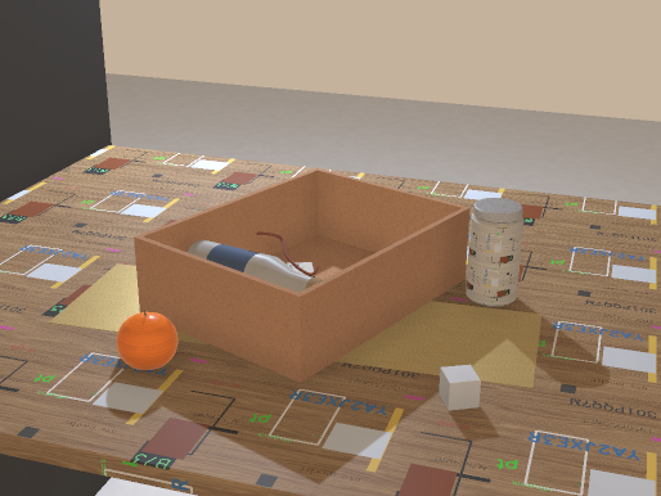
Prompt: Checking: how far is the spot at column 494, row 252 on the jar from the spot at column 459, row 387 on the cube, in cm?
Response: ~28.8 cm

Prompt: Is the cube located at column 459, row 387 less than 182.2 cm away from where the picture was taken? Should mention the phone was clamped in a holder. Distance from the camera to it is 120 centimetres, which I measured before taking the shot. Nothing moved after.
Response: Yes

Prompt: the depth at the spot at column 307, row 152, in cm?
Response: The depth is 522.1 cm.

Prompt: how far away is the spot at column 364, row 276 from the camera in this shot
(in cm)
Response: Depth: 133.3 cm.

